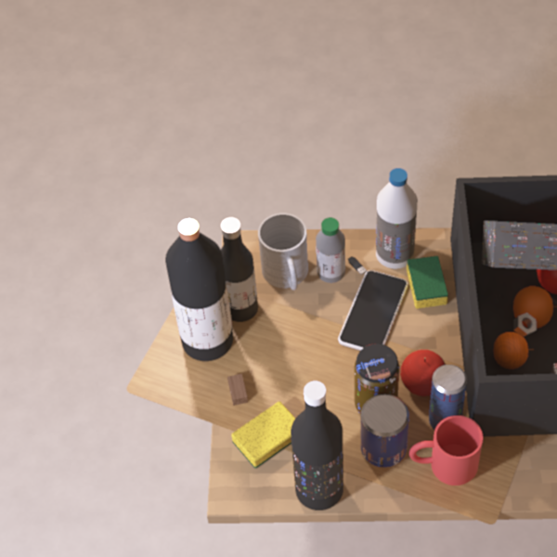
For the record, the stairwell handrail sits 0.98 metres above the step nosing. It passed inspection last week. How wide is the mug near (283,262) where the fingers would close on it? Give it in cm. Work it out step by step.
Depth ≈ 221.0 cm
Edge pixels: (260, 253), (306, 251)
Span in the image = √((306 - 260)² + (253 - 251)²) = 46 px
Focal length ≈ 1310 px
True span = depth · span in the image / focal length = 221.0 · 46 / 1310 = 7.8 cm
